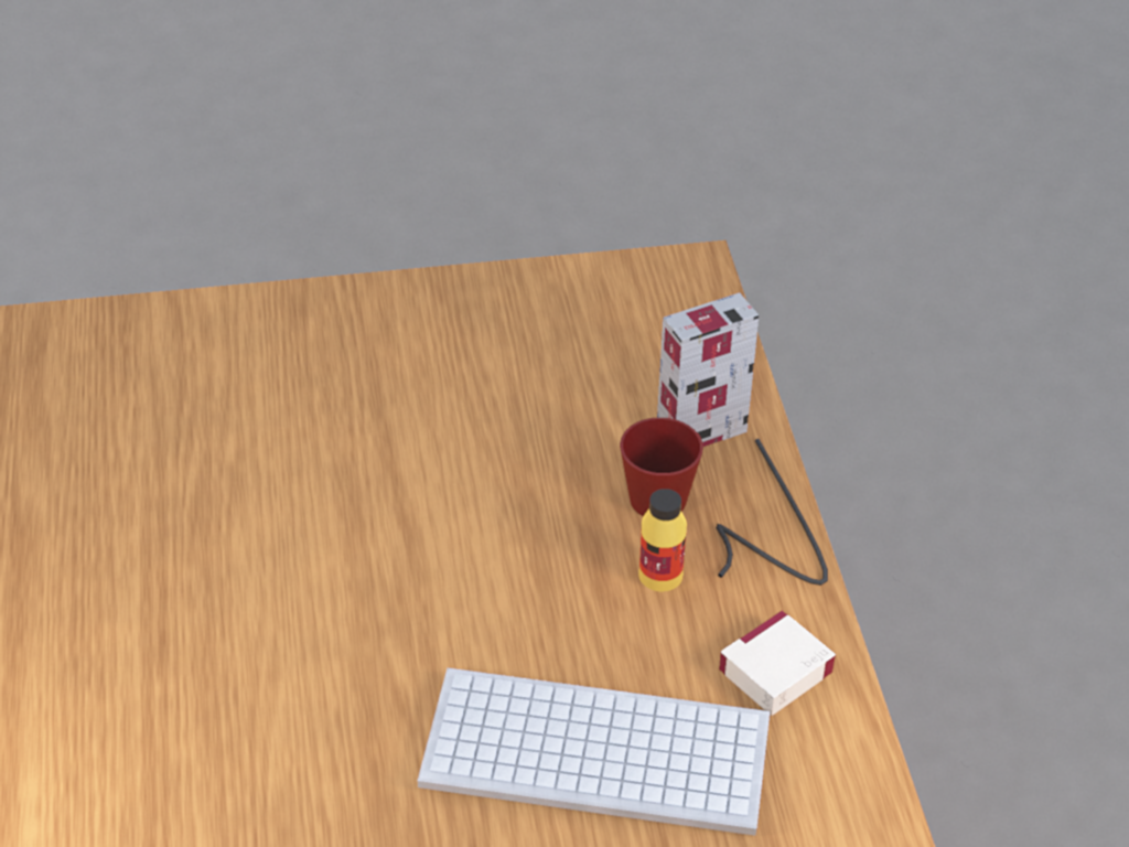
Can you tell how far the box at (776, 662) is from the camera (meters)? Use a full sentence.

Relative to the camera, the box at (776, 662) sits at a depth of 1.86 m.

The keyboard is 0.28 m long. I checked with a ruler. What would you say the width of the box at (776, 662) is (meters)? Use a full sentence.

In reality, the box at (776, 662) is 0.08 m wide.

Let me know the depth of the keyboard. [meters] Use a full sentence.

Measured from the camera, the keyboard is 1.68 m away.

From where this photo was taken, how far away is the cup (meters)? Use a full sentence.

The cup is at a depth of 1.91 m.

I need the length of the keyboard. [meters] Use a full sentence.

The true length of the keyboard, not its pixel size, is 0.28 m.

